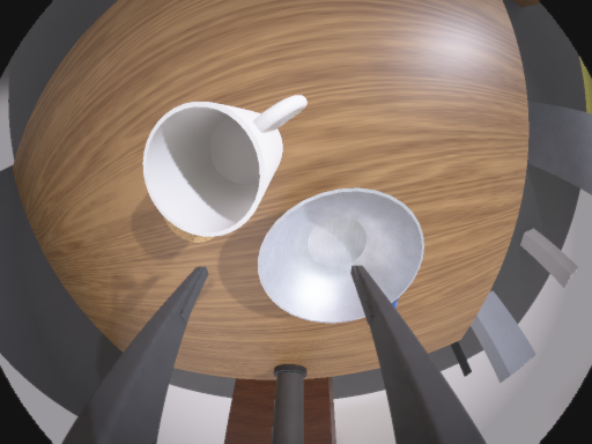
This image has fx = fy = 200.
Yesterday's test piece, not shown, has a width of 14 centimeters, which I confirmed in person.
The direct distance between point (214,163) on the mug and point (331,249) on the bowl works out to 18 centimeters.
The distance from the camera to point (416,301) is 32 centimeters.
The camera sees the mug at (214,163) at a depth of 21 centimeters.
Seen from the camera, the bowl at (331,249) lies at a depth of 26 centimeters.
